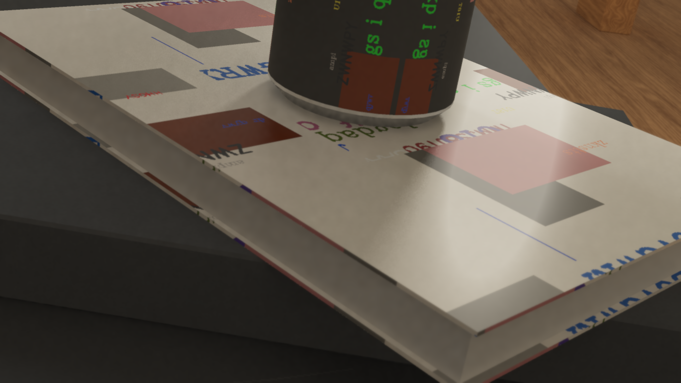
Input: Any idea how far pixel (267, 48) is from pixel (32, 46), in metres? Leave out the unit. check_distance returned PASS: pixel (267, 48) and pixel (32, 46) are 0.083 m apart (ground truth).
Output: 0.083
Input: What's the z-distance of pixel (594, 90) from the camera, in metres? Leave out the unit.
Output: 3.194
